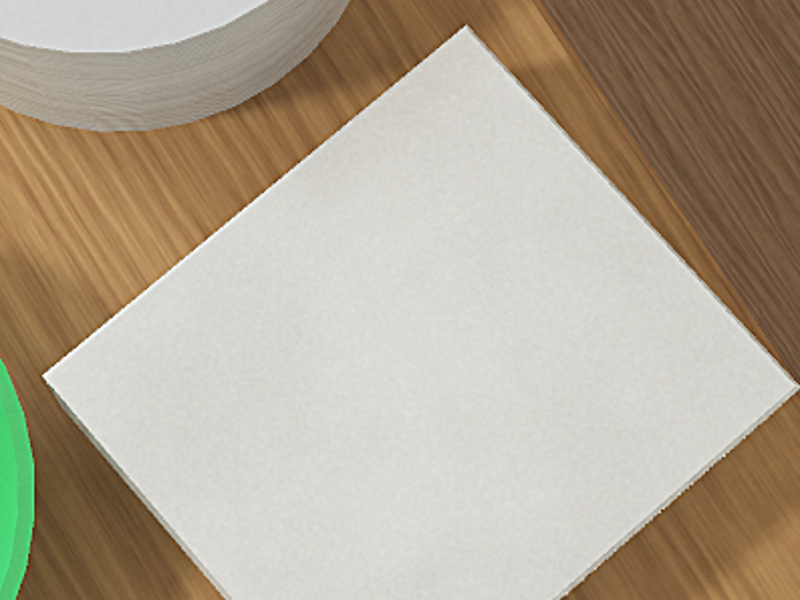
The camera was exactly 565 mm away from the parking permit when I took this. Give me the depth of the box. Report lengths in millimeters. about 416 mm
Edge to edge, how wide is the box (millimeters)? about 102 mm
